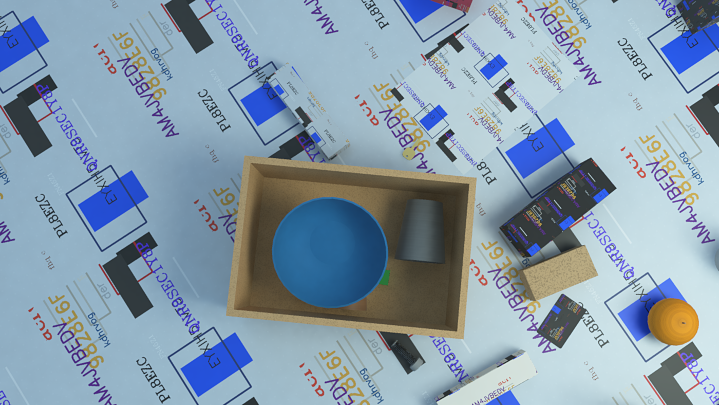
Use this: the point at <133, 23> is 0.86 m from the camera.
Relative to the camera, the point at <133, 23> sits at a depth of 0.86 m.
